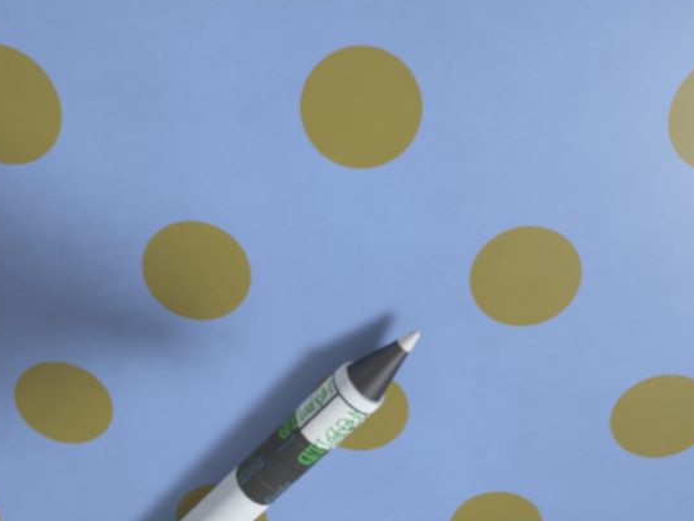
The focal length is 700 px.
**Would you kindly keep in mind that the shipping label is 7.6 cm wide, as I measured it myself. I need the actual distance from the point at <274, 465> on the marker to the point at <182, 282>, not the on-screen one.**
About 4.4 cm

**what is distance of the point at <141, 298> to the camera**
About 14.8 cm

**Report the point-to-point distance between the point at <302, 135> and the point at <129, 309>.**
About 5.4 cm

